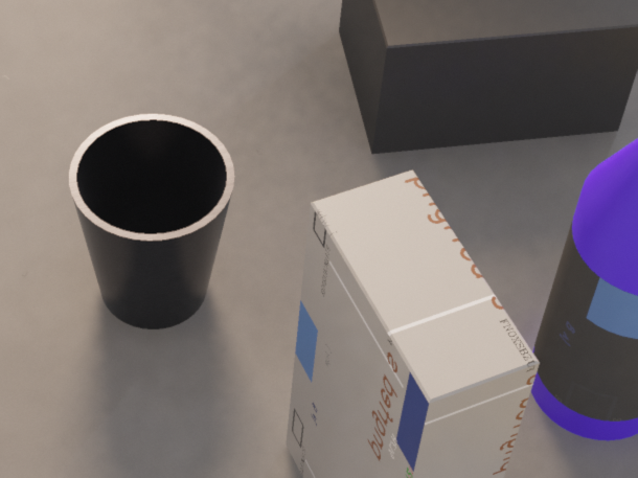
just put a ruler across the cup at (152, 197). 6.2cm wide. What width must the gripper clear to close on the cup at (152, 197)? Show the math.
Actual span ≈ 6.2 cm (your figure)
There's nothing to calculate: the width is 6.2 cm.
